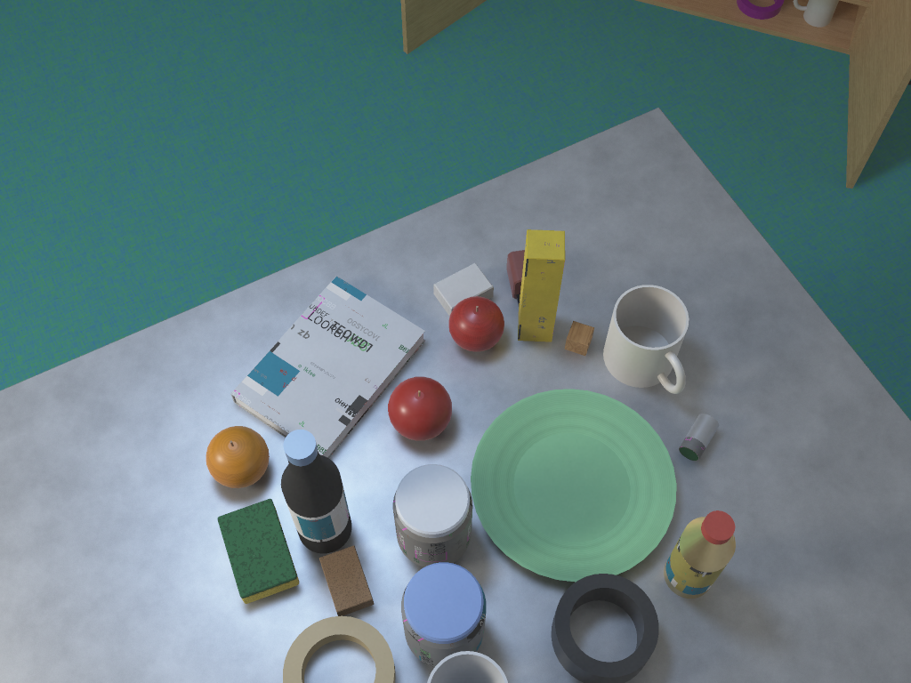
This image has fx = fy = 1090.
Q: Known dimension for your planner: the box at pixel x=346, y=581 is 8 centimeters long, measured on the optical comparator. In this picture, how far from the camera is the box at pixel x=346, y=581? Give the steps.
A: Actual span: about 8.0 cm (your figure)
Edge pixels: (336, 552), (356, 610)
Apparent span = sqrt((356 - 336)^2 + (610 - 552)^2) = 61 px
Distance = focal length * actual span / apparent span = 1090 * 8.0 / 61 = 143.0 cm
